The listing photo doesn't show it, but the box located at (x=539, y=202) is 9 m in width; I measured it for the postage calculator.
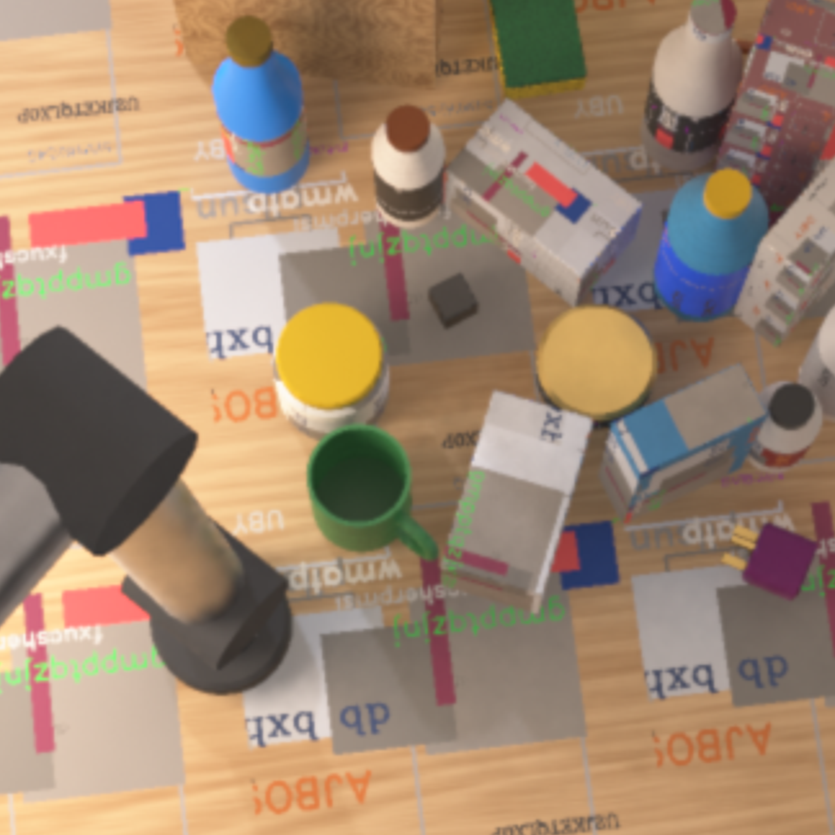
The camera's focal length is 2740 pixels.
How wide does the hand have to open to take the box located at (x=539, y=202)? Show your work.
9 m can't be right, so I'll go by the picture.
Distance from the camera: about 192.2 cm
Edges: (503, 248), (577, 155)
Apparent span = sqrt((577 - 503)^2 + (248 - 155)^2) = 119 px
Actual span = distance from the camera * apparent span / focal length = 192.2 * 119 / 2740 = 8.3 cm
